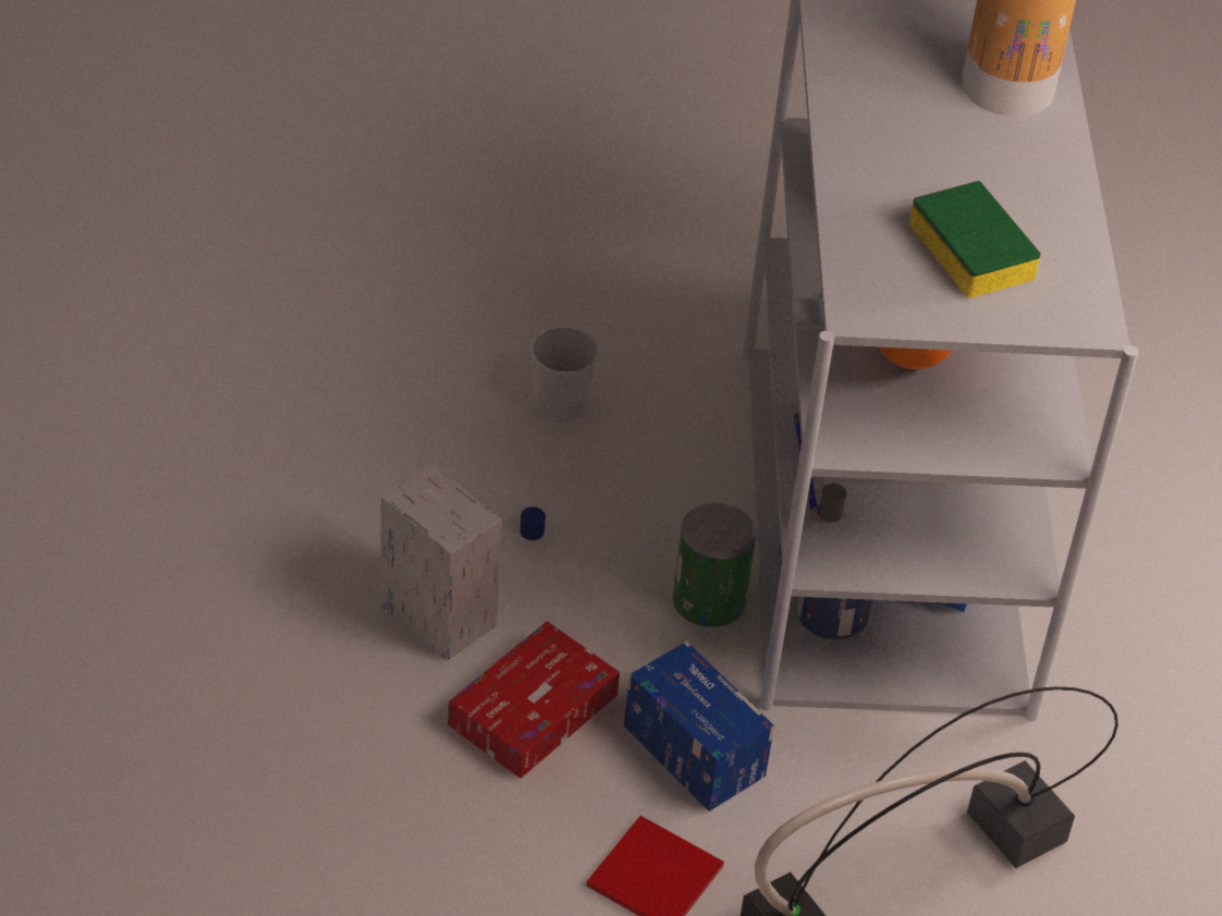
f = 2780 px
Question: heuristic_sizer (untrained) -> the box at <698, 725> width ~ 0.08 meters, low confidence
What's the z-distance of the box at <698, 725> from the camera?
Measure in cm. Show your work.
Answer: Real span: about 10.3 cm
Edge pixels: (660, 762), (734, 687)
Apparent span = sqrt((734 - 660)^2 + (762 - 687)^2) = 105 px
Distance = focal length * real span / apparent span = 2780 * 10.3 / 105 = 272.7 cm
